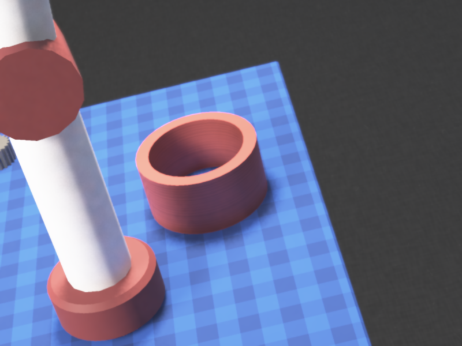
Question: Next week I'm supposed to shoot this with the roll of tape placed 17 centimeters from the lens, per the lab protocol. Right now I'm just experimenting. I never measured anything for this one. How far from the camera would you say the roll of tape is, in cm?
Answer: 73 centimeters

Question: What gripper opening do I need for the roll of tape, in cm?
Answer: 9 centimeters

